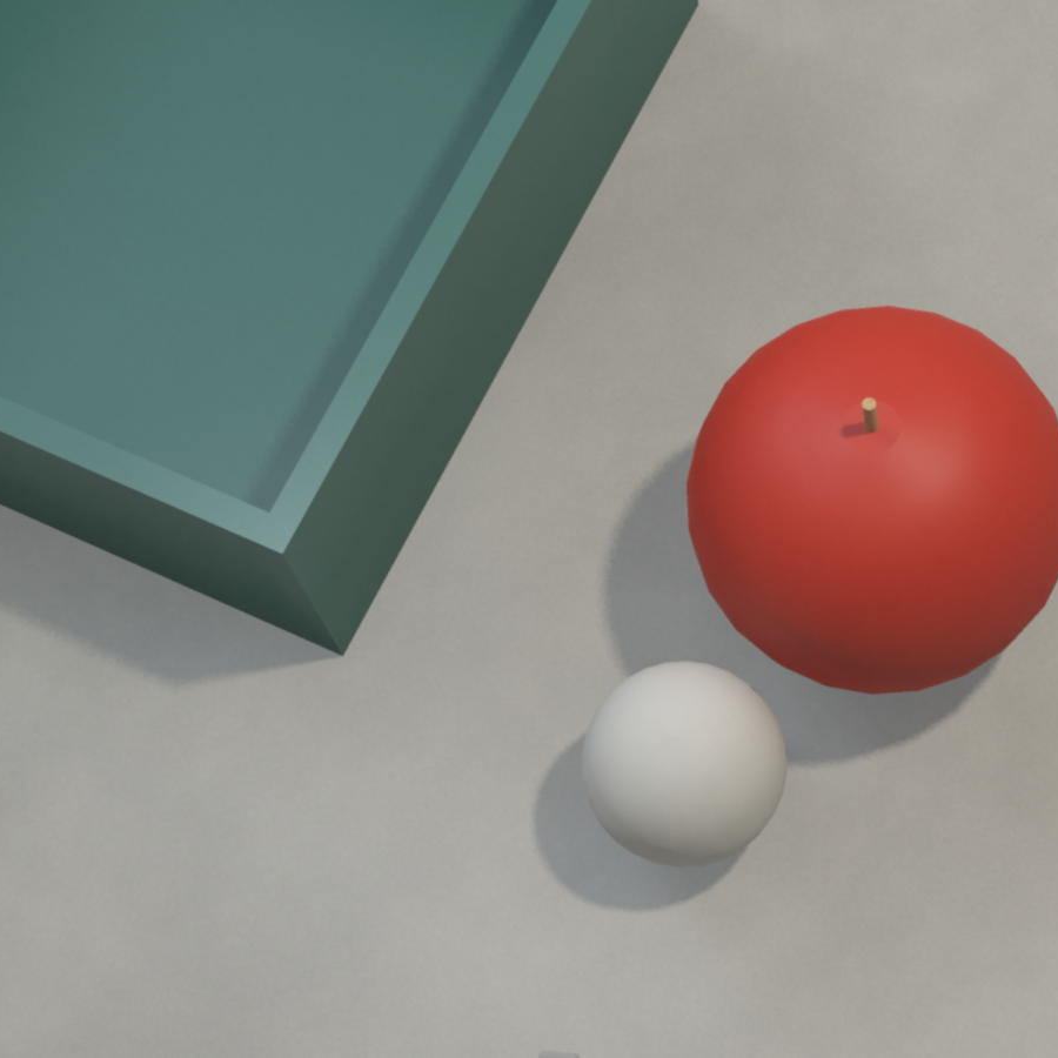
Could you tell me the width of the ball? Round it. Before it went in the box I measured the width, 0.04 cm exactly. It looks closer to 0.04 m, so I'd double-check that 0.04 cm.
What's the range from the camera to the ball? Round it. 0.59 m.
